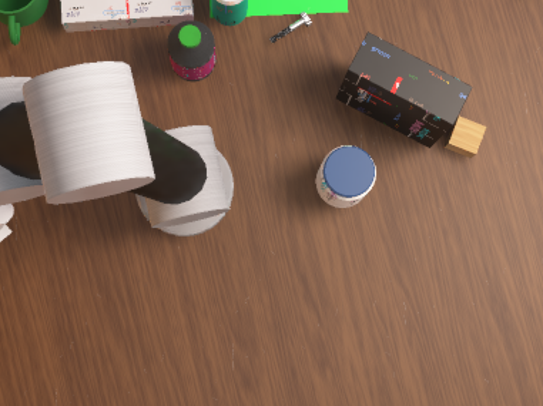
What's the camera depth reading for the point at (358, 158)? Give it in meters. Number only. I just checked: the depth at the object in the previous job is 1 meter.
1.86
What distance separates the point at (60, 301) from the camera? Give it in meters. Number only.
1.95
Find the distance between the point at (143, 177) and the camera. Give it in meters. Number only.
1.31
